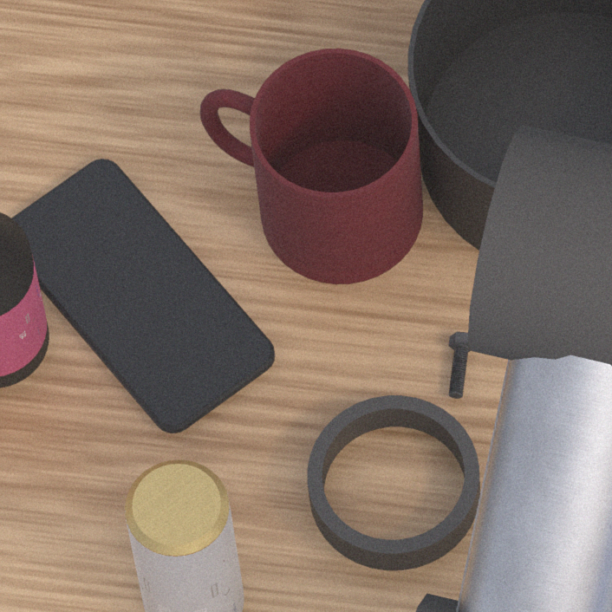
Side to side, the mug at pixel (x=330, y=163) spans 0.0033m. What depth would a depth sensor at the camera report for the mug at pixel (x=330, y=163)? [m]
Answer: Approximately 2.86m.
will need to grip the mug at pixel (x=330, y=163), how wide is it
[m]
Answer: I think there's been a mix-up: it looks like 0.1m, not 0.0033m.
